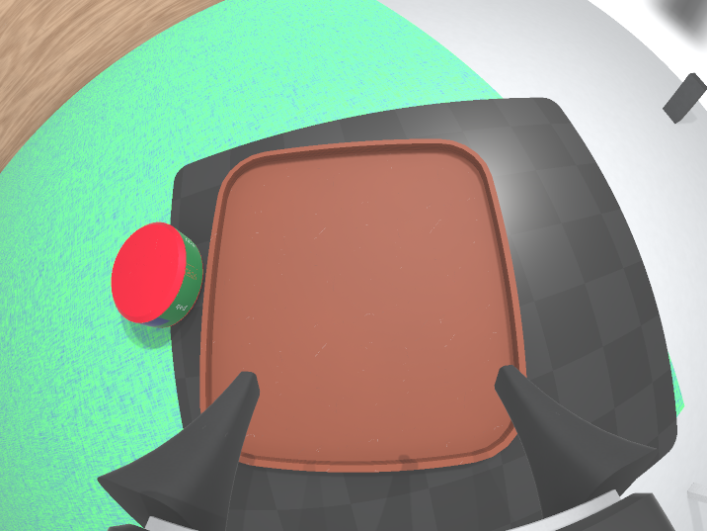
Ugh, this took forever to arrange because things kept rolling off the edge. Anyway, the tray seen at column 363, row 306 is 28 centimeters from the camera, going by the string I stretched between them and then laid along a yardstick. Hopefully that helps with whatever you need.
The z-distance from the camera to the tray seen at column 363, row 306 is 28 centimeters.
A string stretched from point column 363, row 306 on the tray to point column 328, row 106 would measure 27 centimeters.
